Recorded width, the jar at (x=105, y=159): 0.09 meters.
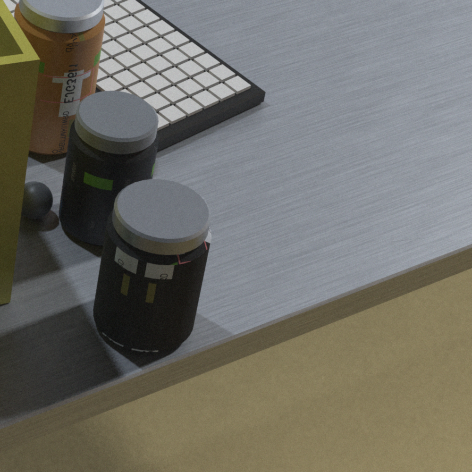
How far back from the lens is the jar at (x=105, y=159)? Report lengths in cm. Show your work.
Actual size ~ 9.0 cm, as given
Edge pixels: (65, 161), (152, 175)
Size in the image = sqrt((152 - 65)**2 + (175 - 161)**2) = 88 px
Focal length ~ 2040 px
Depth = focal length * actual size / size in the image = 2040 * 9.0 / 88 = 208.6 cm
